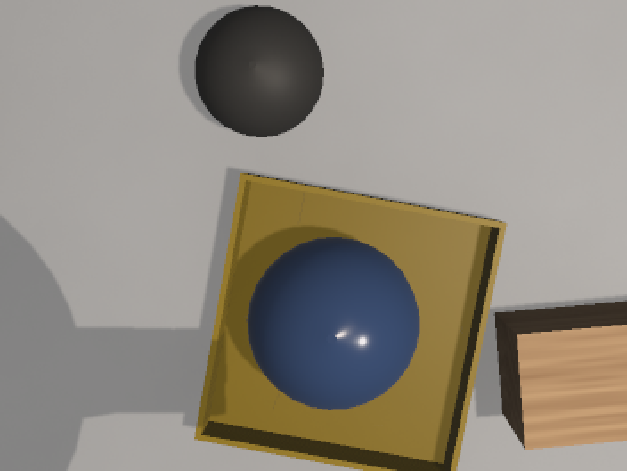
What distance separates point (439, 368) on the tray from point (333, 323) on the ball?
0.072 m
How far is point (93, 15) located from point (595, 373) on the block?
0.212 m
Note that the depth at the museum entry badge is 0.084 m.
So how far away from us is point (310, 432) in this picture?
0.326 m
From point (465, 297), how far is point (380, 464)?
0.067 m
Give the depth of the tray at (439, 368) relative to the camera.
0.323 m
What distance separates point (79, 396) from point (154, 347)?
0.034 m
